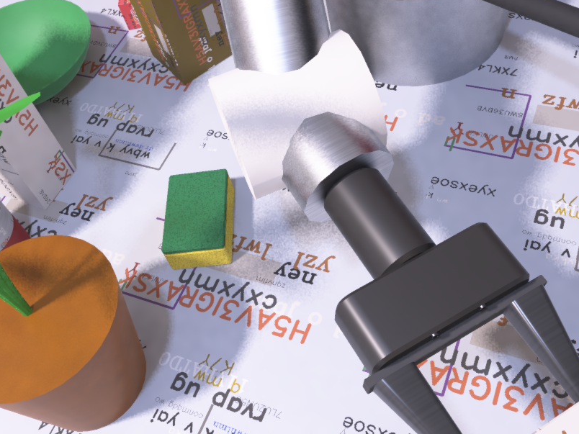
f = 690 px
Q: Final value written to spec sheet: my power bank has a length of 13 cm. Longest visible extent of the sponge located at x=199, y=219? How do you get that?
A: Depth ≈ 65.6 cm
Opposite edges: (196, 266), (199, 172)
Apparent size = √((199 − 196)² + (266 − 172)²) = 94 px
Real size = depth × apparent size ÷ focal length = 65.6 × 94 ÷ 690 = 8.9 cm
